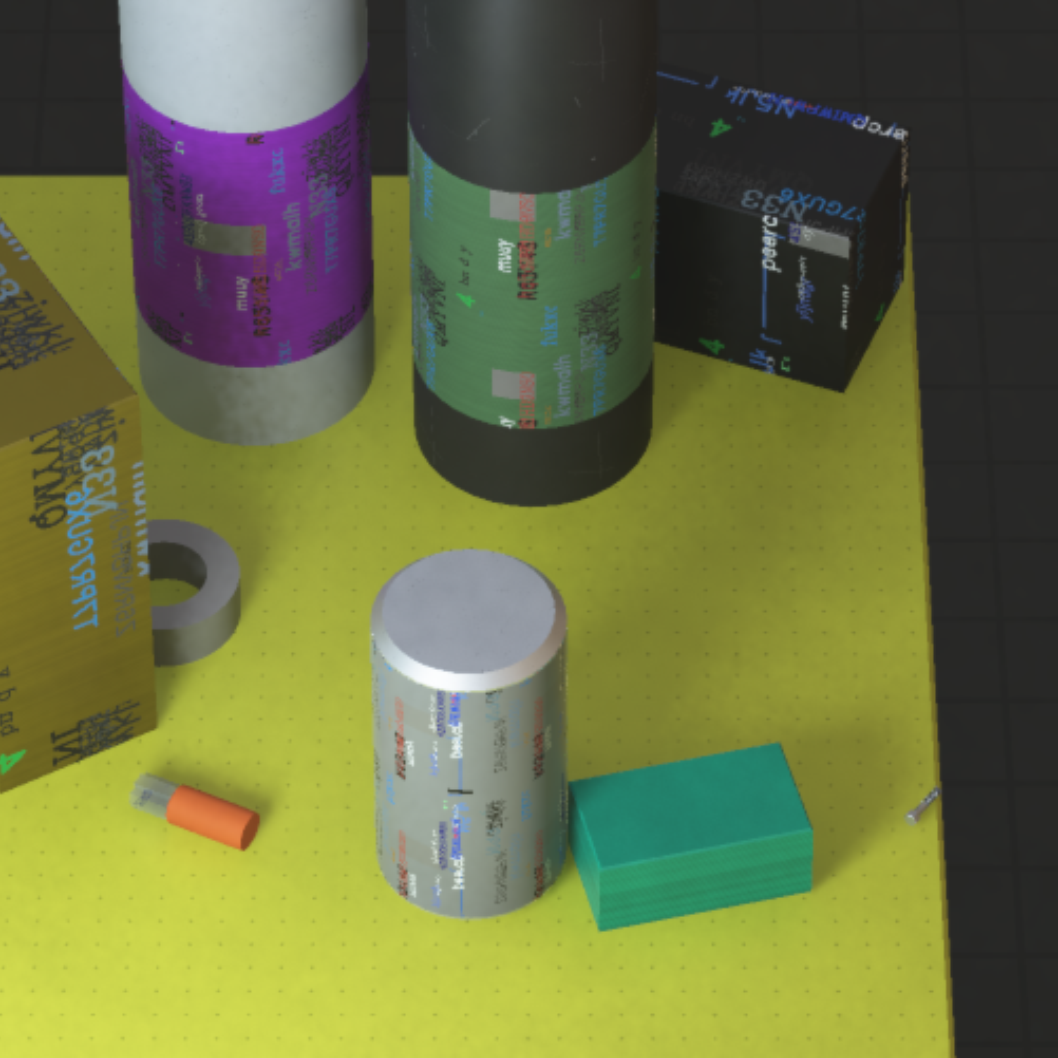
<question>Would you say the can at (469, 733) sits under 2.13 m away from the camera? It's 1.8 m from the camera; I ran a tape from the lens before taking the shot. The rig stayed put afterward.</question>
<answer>yes</answer>
